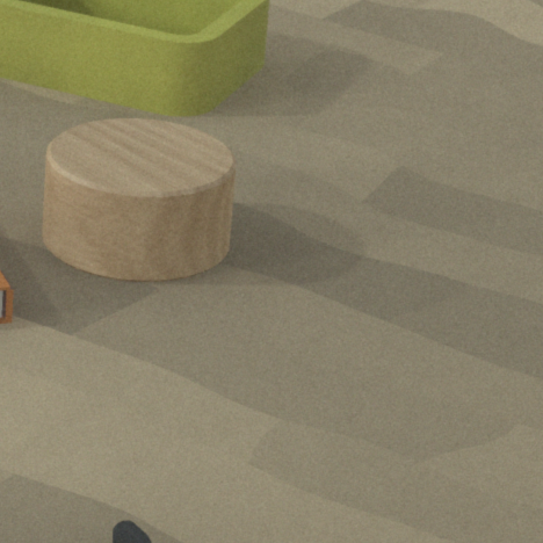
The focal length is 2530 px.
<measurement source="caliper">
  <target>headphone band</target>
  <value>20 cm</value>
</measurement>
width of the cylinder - 6 cm
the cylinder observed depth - 73 cm
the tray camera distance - 86 cm
